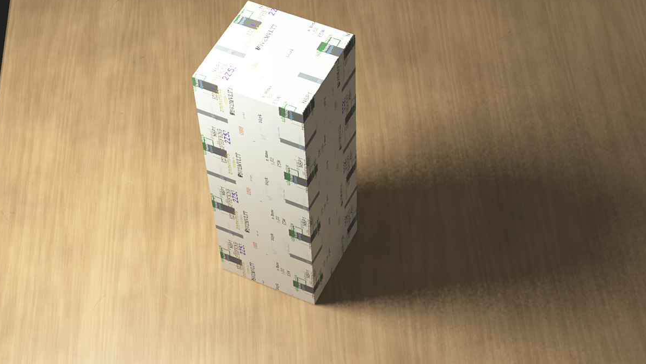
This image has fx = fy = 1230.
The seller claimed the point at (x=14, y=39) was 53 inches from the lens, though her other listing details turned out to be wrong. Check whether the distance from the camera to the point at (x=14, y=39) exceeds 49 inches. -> no
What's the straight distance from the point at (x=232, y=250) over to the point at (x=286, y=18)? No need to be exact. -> 7 inches
